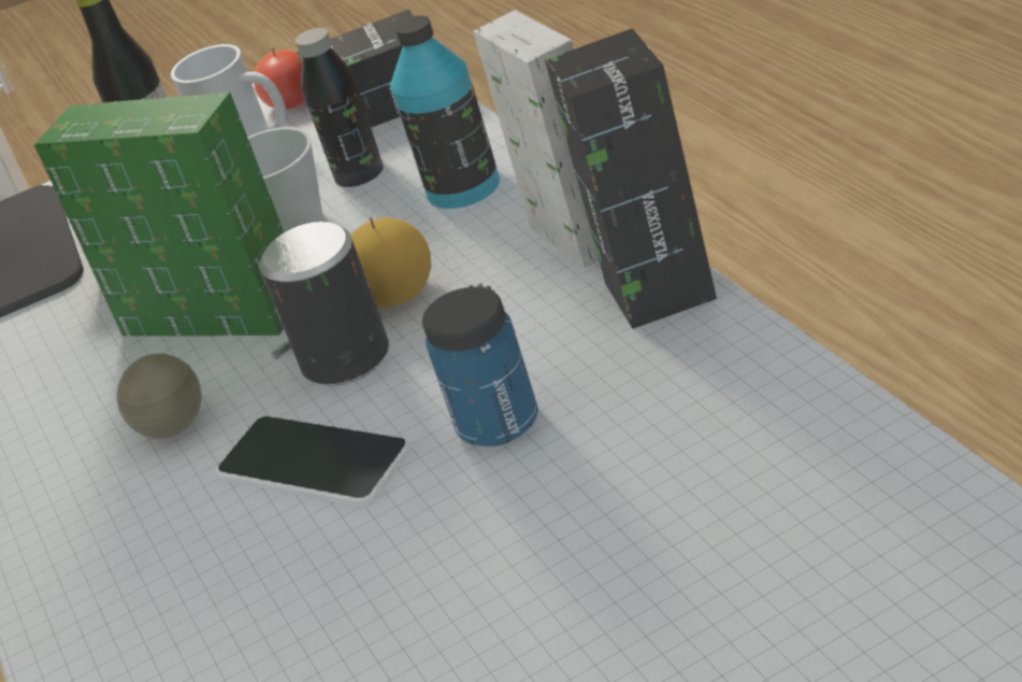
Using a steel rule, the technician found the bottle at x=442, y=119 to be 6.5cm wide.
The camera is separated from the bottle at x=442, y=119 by 143.7cm.
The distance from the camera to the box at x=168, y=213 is 136.9cm.
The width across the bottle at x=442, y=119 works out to 6.5cm.
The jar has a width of 6.1cm.
